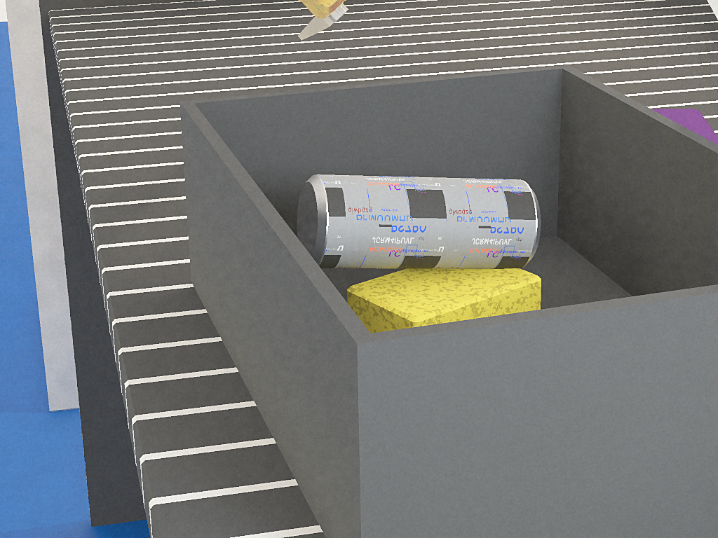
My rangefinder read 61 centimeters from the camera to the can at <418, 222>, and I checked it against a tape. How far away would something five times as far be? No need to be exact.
305 centimeters
